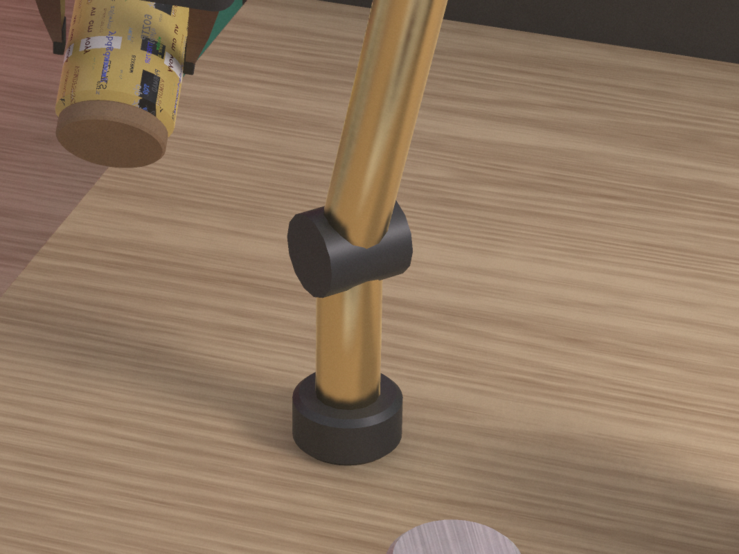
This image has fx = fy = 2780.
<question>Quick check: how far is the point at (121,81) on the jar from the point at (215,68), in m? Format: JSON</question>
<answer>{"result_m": 0.34}</answer>
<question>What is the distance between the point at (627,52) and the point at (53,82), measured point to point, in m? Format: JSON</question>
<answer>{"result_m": 1.63}</answer>
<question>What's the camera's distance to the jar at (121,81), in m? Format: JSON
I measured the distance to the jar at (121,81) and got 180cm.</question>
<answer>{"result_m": 1.8}</answer>
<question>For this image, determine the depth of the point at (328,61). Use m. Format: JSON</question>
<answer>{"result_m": 2.14}</answer>
